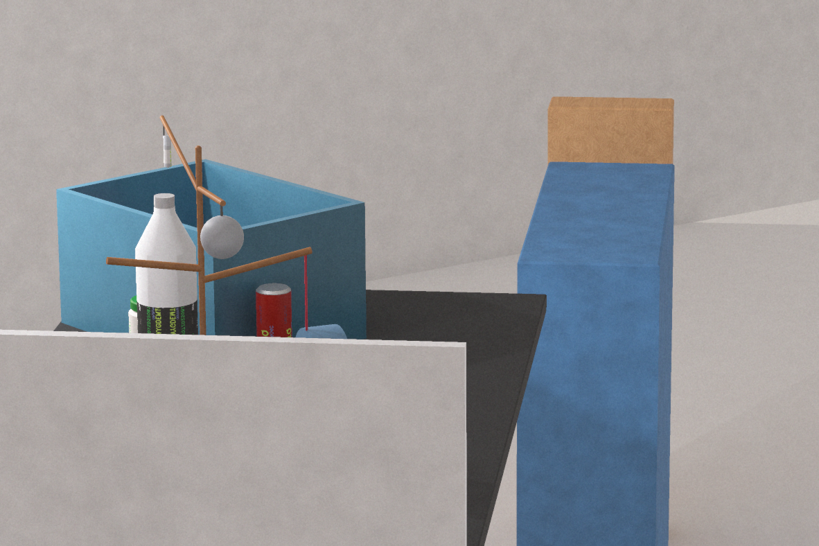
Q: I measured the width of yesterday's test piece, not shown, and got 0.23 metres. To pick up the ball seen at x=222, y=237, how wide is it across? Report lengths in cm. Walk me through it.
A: Depth ≈ 403.5 cm
Edge pixels: (200, 237), (243, 237)
Size in pixels = 243 - 200 = 43 px
Focal length ≈ 3110 px
Actual size = depth × size in pixels / focal length = 403.5 × 43 / 3110 = 5.6 cm
